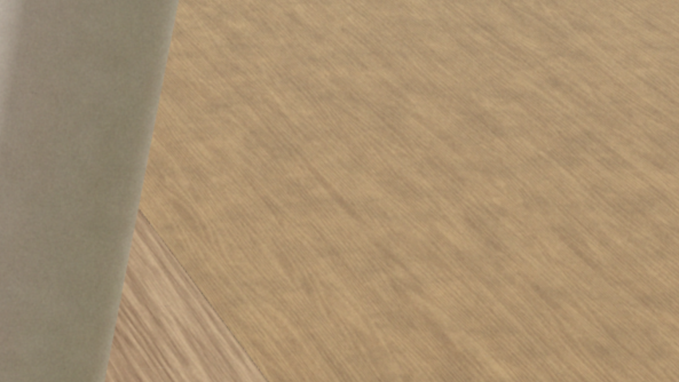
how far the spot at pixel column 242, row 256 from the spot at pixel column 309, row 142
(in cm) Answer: 37 cm
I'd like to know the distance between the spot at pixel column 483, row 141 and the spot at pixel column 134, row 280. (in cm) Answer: 202.8 cm
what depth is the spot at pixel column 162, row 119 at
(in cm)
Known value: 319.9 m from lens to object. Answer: I think there's been a mix-up: it looks like 319.9 cm, not 319.9 m.
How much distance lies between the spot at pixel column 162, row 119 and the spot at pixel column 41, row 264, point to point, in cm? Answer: 284.2 cm
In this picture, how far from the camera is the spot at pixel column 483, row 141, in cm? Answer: 317.5 cm
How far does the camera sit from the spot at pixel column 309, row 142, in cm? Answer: 314.7 cm
